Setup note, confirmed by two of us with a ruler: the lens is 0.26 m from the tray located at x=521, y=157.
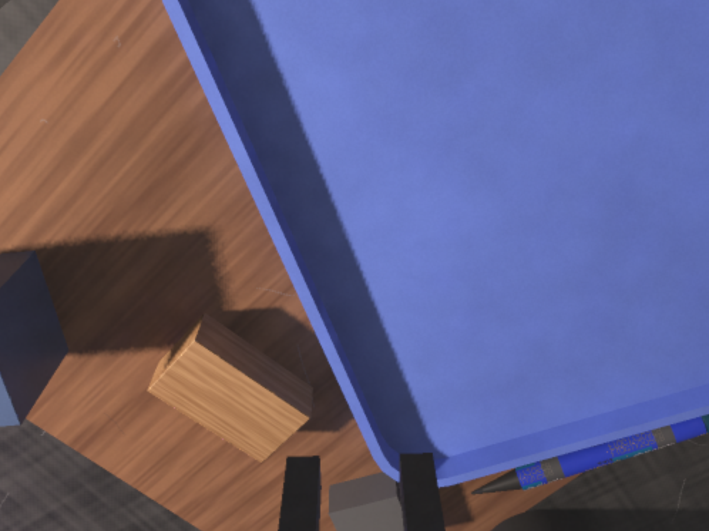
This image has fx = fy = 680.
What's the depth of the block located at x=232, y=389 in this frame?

The camera is 0.286 m from the block located at x=232, y=389.

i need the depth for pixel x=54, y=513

0.348 m from the camera.

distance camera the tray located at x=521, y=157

It's 0.26 m away.

